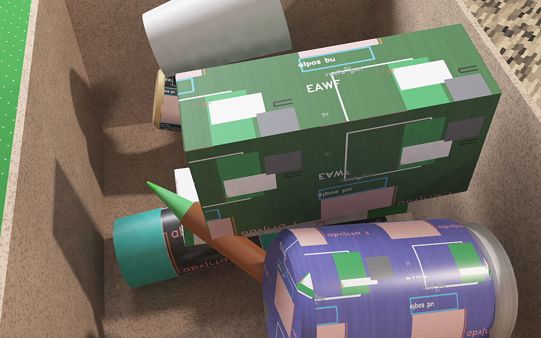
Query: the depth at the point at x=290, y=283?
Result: Approximately 30.2 cm
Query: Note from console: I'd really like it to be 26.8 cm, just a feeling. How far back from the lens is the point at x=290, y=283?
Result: Approximately 30.2 cm
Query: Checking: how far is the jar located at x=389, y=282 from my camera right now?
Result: Approximately 29.7 cm
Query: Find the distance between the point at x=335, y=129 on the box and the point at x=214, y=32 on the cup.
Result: Approximately 16 cm
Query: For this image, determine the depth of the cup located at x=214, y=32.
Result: Approximately 42.8 cm
